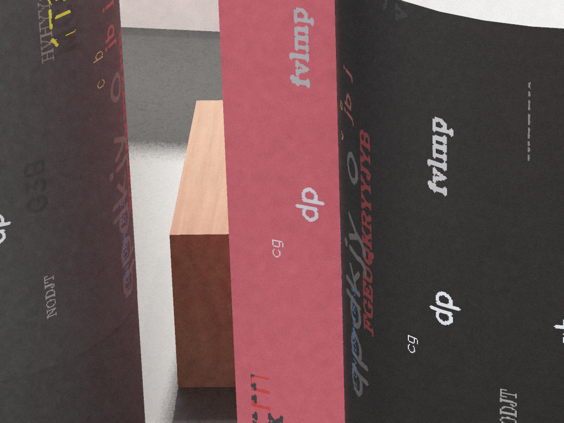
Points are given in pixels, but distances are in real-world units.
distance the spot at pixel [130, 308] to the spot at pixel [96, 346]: 16mm
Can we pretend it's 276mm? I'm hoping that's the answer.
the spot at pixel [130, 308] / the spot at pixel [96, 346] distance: 16mm
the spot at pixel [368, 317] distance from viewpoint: 407mm
